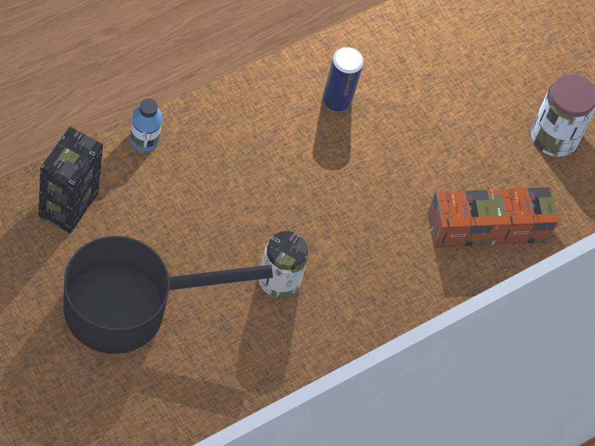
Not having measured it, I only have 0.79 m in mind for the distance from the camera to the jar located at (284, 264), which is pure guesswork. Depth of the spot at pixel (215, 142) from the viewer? 3.48 m.
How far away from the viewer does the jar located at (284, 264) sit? 3.25 m.
